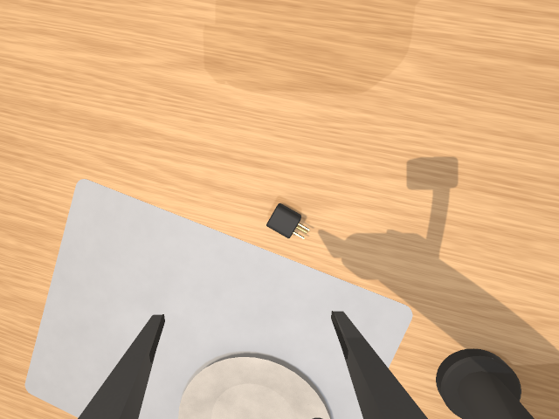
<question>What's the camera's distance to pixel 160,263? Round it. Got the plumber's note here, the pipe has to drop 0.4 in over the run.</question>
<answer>19 in</answer>
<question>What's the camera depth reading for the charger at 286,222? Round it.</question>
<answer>17 in</answer>
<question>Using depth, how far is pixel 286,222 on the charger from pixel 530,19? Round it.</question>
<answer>14 in</answer>
